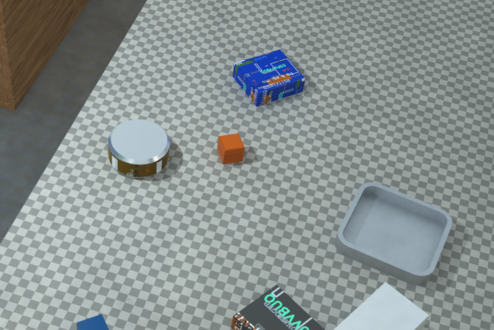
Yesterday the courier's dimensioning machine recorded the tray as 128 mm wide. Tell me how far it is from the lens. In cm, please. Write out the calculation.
True size ≈ 12.8 cm (as stated)
Opposite edges: (346, 213), (440, 252)
Apparent size = √((440 − 346)² + (252 − 213)²) = 102 px
Focal length ≈ 860 px
Depth = focal length × true size / apparent size = 860 × 12.8 / 102 = 107.9 cm
